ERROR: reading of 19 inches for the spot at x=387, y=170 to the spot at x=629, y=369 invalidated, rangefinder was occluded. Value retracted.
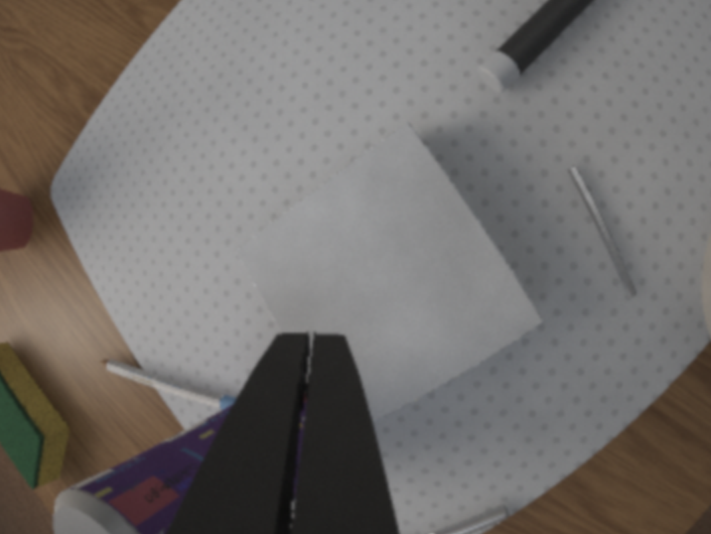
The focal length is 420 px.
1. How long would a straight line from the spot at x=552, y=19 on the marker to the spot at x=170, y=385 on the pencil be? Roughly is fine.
11 inches
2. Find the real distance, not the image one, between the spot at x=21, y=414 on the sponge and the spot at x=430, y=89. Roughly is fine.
14 inches
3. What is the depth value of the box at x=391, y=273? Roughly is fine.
7 inches
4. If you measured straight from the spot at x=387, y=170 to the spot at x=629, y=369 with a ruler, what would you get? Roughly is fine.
6 inches
